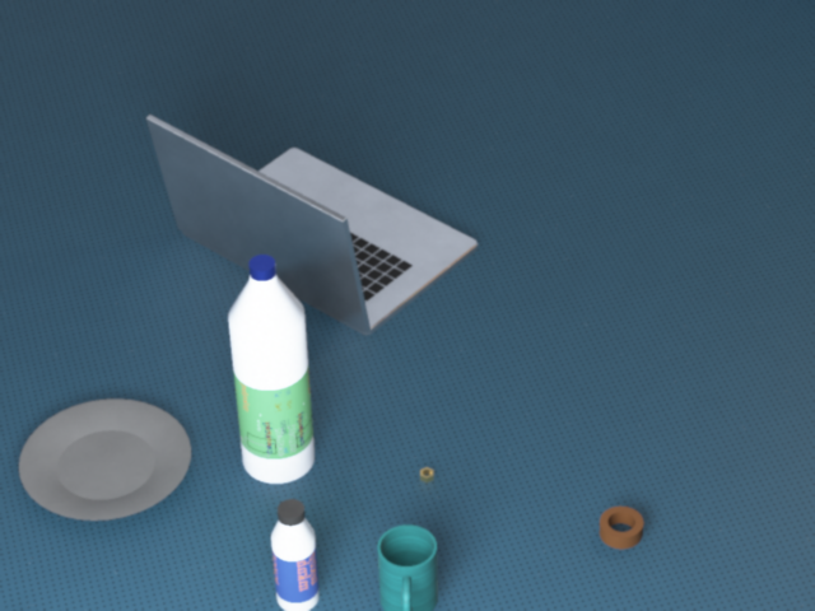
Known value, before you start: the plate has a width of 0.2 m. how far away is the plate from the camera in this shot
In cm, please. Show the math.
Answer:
Actual size ≈ 20.0 cm (given)
Endpoints: (19, 469), (190, 450)
Size in pixels = √((190 − 19)² + (469 − 450)²) = 172 px
Focal length ≈ 2370 px
Depth = focal length × actual size / size in pixels = 2370 × 20.0 / 172 = 275.6 cm
